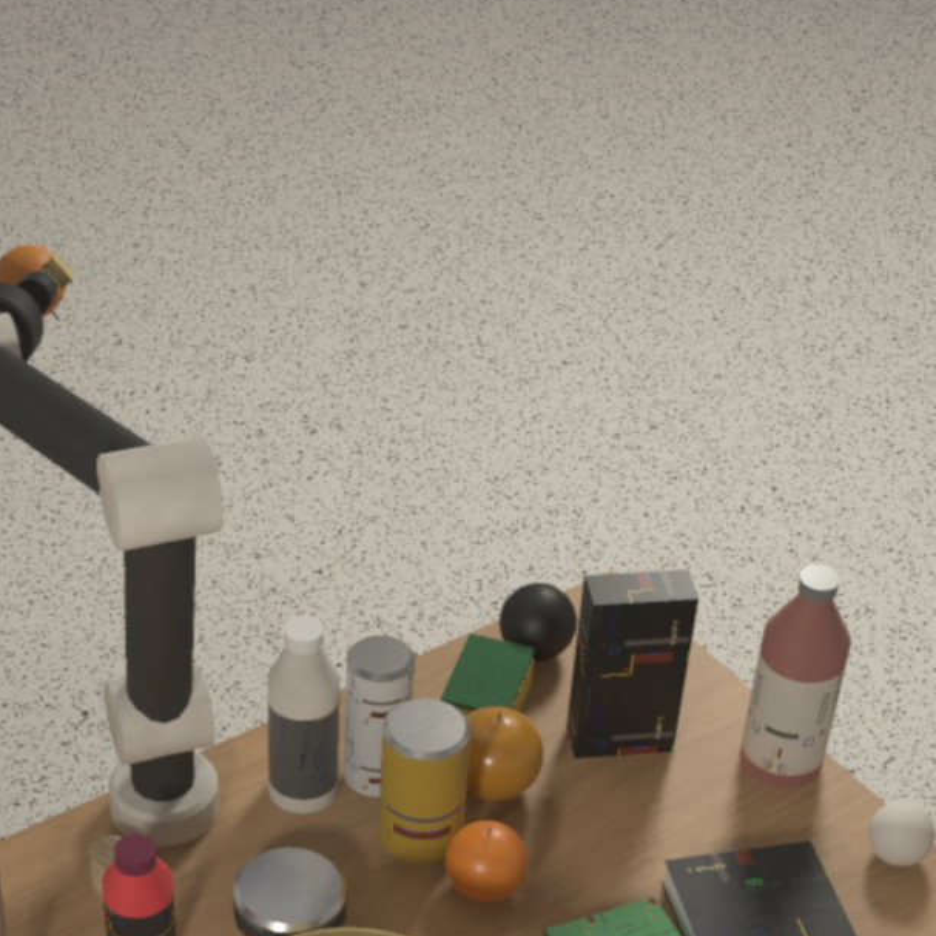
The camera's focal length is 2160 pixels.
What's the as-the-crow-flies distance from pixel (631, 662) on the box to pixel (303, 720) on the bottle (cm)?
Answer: around 27 cm
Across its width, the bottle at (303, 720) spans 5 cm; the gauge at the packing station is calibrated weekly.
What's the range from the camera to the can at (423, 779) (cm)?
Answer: around 148 cm
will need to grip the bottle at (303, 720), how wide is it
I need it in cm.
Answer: 5 cm
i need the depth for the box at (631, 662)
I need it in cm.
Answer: around 156 cm
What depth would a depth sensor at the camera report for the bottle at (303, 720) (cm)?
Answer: around 151 cm
